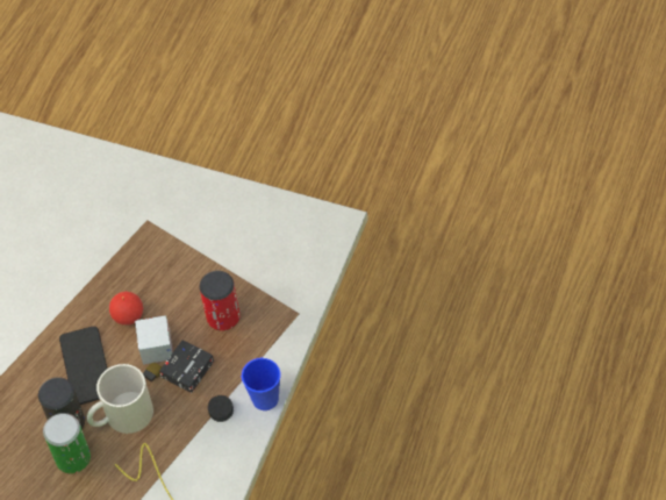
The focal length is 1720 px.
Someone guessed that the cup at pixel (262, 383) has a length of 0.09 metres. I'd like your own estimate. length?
0.1 metres
